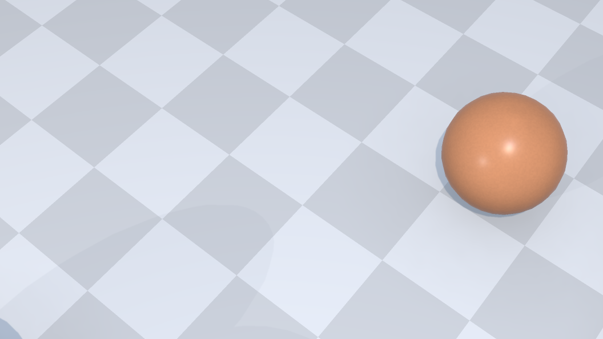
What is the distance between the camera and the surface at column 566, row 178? approx. 0.29 m
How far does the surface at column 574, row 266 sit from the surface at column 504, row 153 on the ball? approx. 0.053 m
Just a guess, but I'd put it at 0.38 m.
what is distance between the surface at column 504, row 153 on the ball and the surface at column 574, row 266 approx. 0.053 m
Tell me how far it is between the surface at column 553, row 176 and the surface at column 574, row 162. approx. 0.044 m
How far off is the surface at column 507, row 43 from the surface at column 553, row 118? approx. 0.078 m
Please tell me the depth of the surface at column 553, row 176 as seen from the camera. approx. 0.256 m
